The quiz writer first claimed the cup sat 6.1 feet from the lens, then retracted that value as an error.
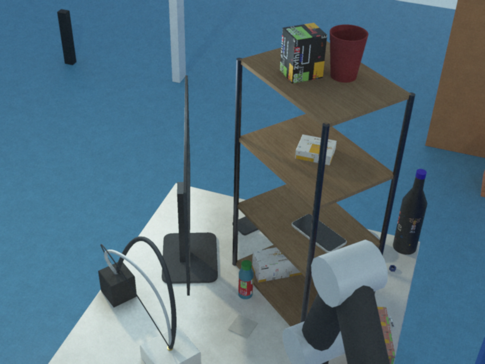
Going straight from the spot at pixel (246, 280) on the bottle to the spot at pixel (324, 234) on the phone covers 0.9 feet.
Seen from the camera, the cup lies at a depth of 5.2 feet.
